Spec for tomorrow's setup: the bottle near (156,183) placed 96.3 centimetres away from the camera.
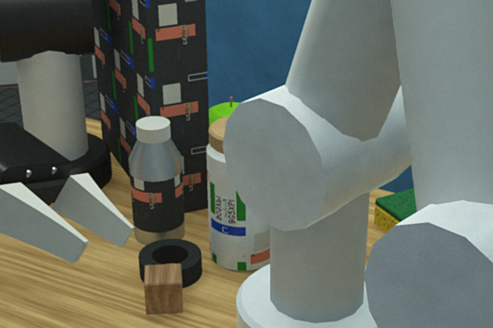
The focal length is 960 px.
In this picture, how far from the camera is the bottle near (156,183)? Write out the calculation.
Real span ≈ 4.6 cm
Edge pixels: (130, 182), (182, 178)
Span in pixels = sqrt((182 - 130)^2 + (182 - 178)^2) = 52 px
Distance = focal length * real span / span in pixels = 960 * 4.6 / 52 = 84.9 cm
